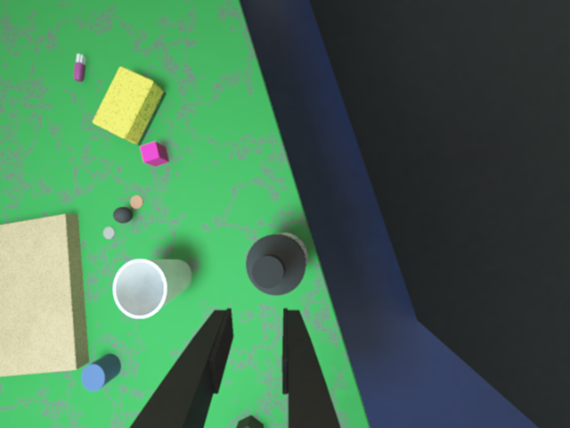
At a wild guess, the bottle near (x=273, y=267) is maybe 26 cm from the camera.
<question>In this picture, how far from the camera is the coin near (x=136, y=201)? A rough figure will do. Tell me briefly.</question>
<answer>The coin near (x=136, y=201) is at a depth of 40 cm.</answer>
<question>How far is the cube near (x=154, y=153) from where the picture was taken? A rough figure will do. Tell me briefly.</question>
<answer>The depth of the cube near (x=154, y=153) is 37 cm.</answer>
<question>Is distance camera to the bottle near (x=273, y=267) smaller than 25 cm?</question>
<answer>yes</answer>
